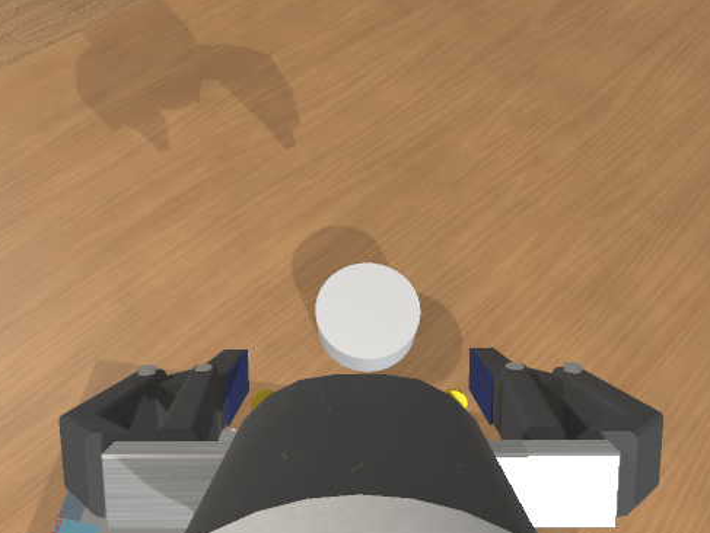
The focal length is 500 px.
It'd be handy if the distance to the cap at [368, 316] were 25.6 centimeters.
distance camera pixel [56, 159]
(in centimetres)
It's 34.1 centimeters away.

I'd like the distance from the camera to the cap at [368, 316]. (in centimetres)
I'd say 26.2 centimeters.

